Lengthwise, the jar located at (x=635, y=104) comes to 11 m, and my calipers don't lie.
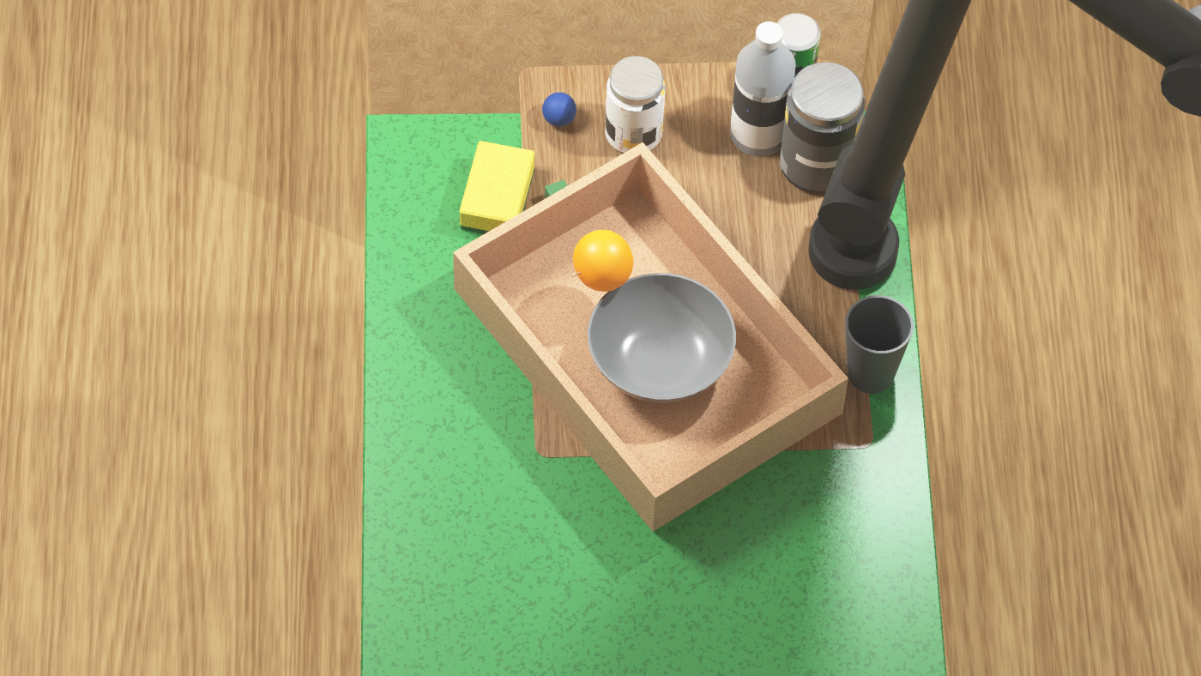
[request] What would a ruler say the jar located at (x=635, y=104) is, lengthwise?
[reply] I think there's been a mix-up: it looks like 11 cm, not 11 m.
